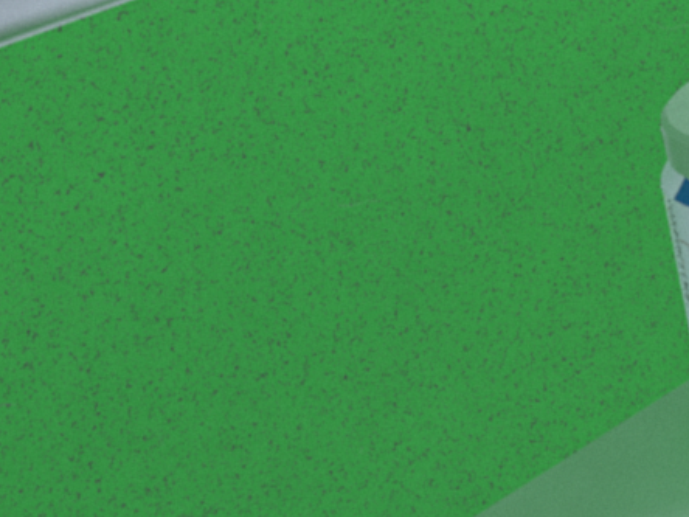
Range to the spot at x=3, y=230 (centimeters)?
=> approximately 111.4 cm
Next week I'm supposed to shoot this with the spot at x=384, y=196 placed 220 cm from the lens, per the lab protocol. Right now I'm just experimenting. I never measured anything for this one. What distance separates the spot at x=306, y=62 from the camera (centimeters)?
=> approximately 118.1 cm
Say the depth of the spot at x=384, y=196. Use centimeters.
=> approximately 121.3 cm
